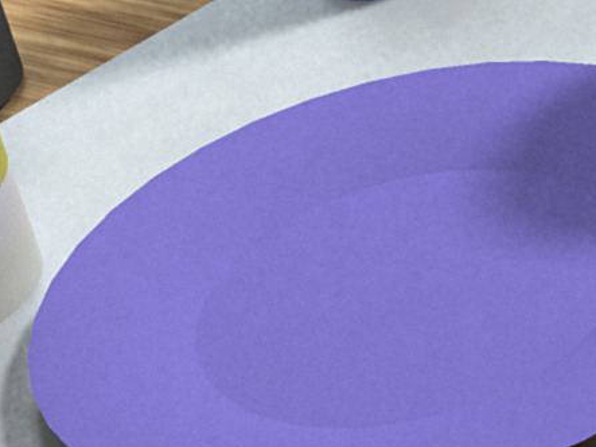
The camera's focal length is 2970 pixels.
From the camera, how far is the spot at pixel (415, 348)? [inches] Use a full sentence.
The depth of the spot at pixel (415, 348) is 35 in.

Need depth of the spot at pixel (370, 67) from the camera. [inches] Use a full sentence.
The spot at pixel (370, 67) is at a depth of 41.4 in.

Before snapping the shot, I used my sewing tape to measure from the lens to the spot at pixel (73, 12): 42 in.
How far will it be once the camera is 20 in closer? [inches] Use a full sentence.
That comes to 22 in.

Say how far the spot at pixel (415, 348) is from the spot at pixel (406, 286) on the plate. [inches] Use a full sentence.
The spot at pixel (406, 286) on the plate and the spot at pixel (415, 348) are 1.3 in apart.

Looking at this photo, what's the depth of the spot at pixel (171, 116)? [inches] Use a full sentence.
The spot at pixel (171, 116) sits 38.5 in from the camera.

